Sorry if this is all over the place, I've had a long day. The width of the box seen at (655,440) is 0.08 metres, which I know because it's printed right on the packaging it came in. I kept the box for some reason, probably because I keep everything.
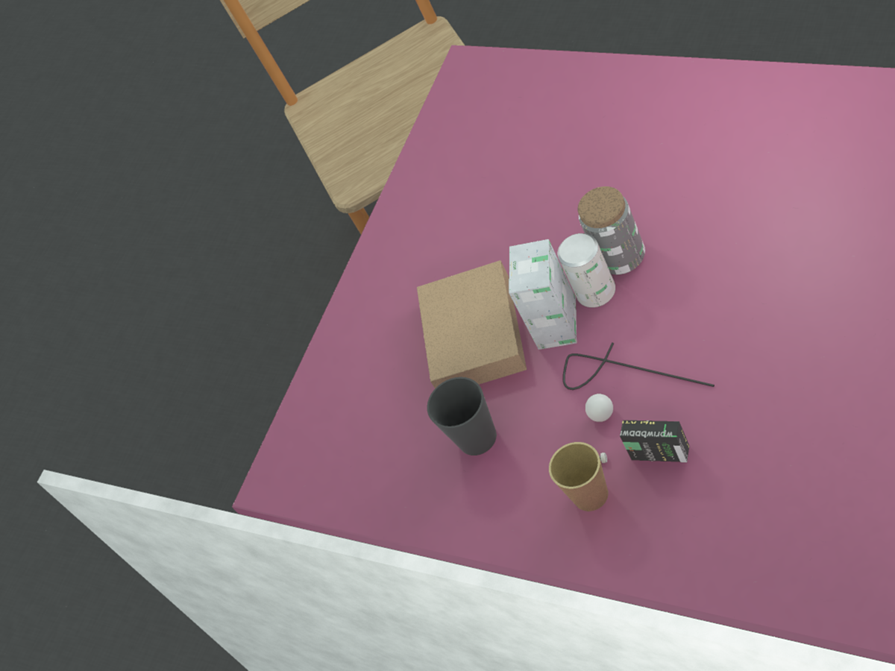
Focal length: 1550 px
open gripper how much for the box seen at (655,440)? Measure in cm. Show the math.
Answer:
Real size ≈ 8.0 cm (from the question)
So the width is 8.0 cm.
